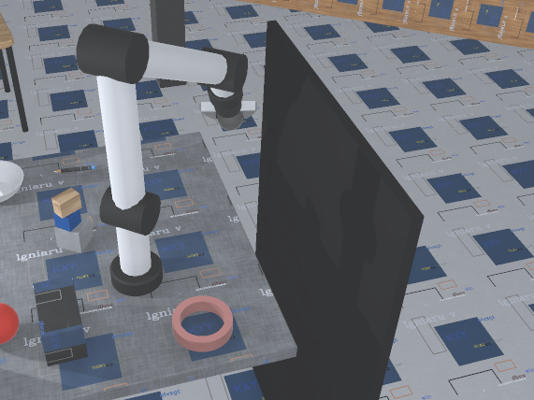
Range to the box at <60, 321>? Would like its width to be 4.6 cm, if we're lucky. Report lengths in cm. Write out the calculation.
True span ≈ 6.1 cm
Edge pixels: (40, 324), (79, 316)
Span in pixels = √((79 − 40)² + (324 − 316)²) = 40 px
Focal length ≈ 710 px
Depth = focal length × true span ÷ span in pixels = 710 × 6.1 ÷ 40 = 108.3 cm
